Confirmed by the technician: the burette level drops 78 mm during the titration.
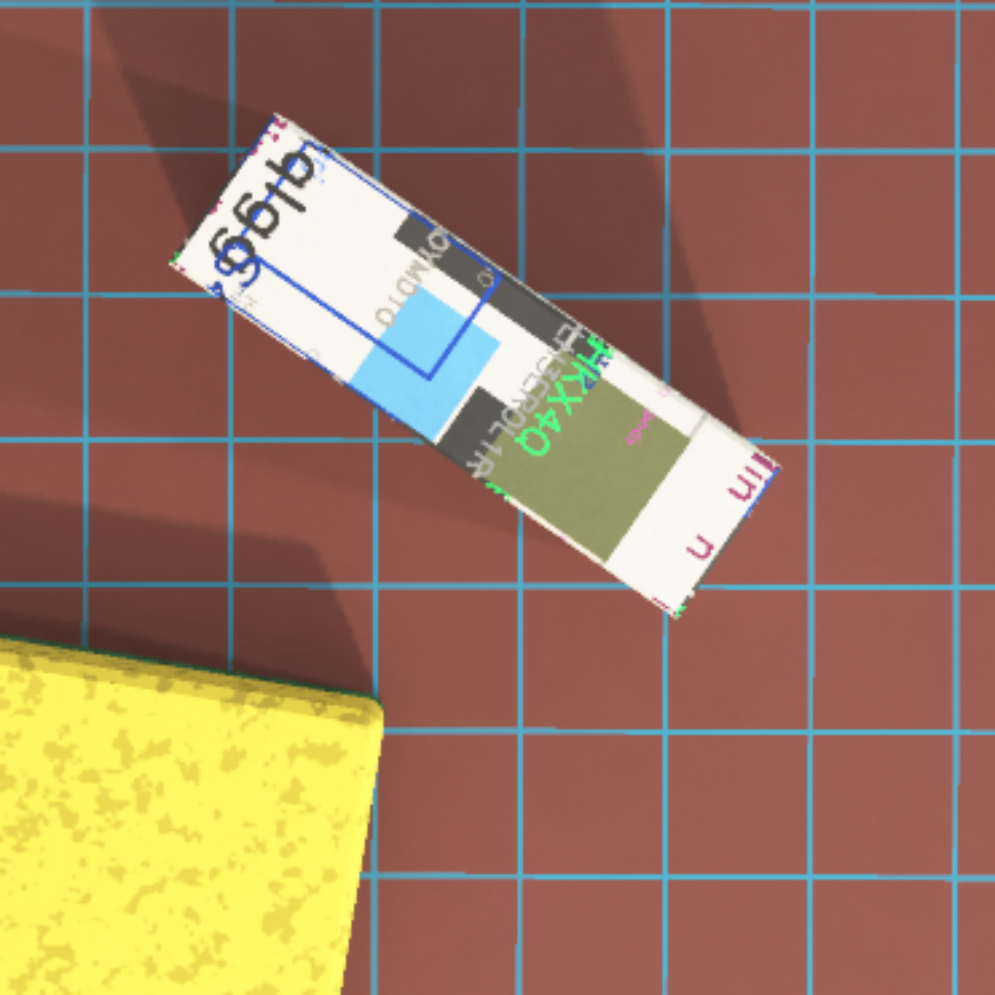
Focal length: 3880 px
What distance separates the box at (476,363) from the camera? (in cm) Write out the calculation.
Physical span: about 2.7 cm
Edges: (424, 438), (530, 287)
Span in the image = sqrt((530 - 424)^2 + (438 - 287)^2) = 184 px
Distance = focal length * physical span / span in the image = 3880 * 2.7 / 184 = 56.9 cm
